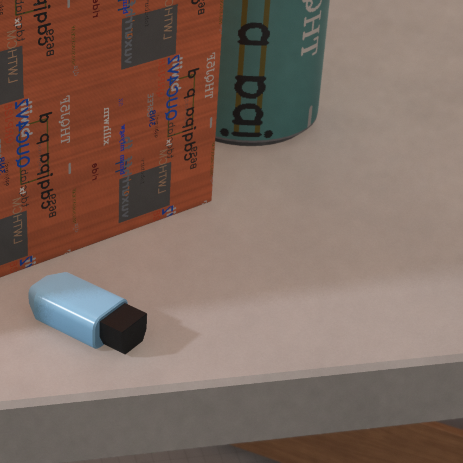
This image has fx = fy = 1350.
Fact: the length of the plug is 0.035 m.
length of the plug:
0.035 m
